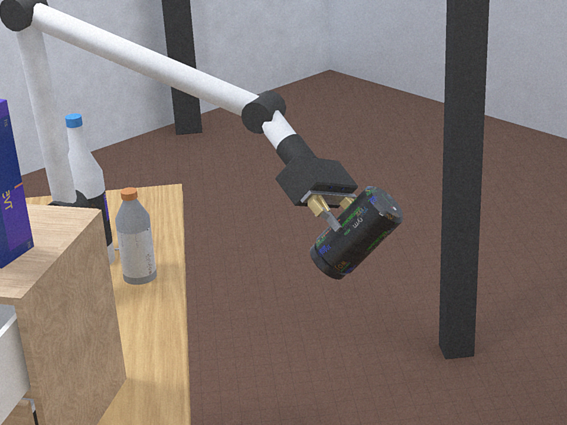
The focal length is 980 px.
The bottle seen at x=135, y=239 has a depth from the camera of 1.78m.
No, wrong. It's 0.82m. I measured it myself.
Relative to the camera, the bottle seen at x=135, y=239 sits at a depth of 0.82m.
